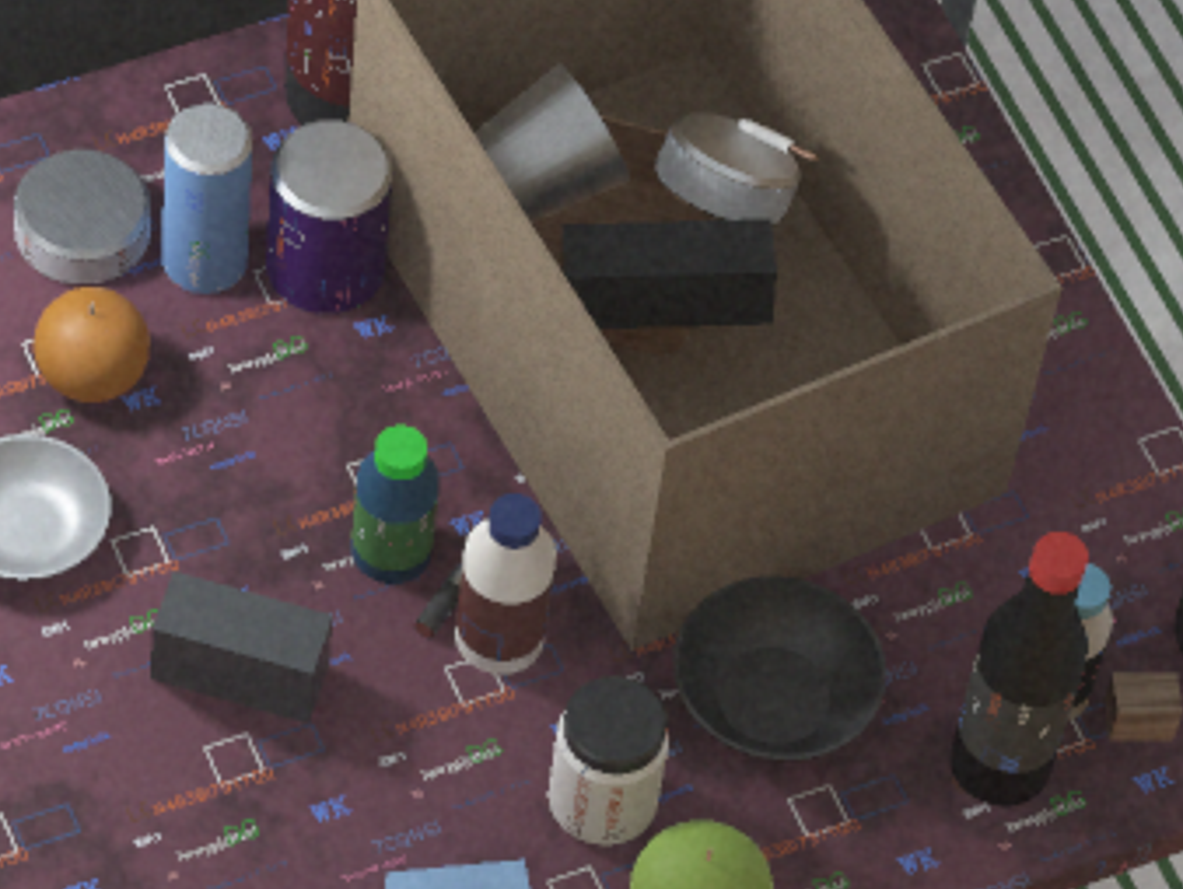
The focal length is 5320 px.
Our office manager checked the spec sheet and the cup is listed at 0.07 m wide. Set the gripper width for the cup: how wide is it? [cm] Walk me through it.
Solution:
Actual span ≈ 7.0 cm, as given
Answer: 7.0 cm
